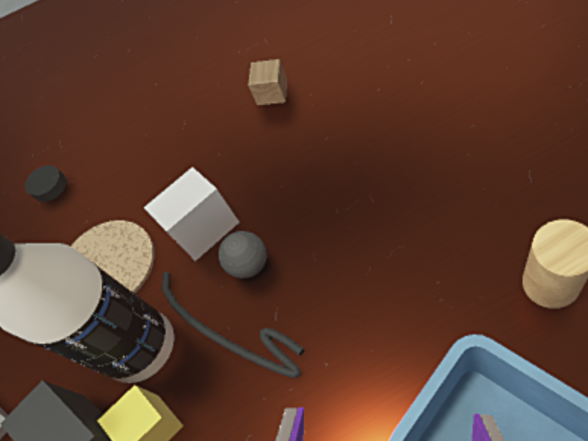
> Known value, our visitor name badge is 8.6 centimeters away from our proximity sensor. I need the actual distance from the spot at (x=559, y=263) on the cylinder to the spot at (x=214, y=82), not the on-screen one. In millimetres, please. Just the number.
417
